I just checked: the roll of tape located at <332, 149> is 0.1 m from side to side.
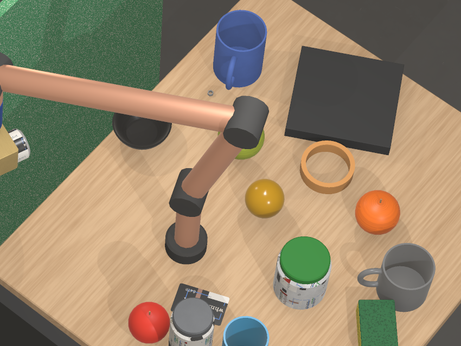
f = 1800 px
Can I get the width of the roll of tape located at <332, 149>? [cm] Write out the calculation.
True size ≈ 10.0 cm (from the question)
There's nothing to calculate: the width is 10.0 cm.
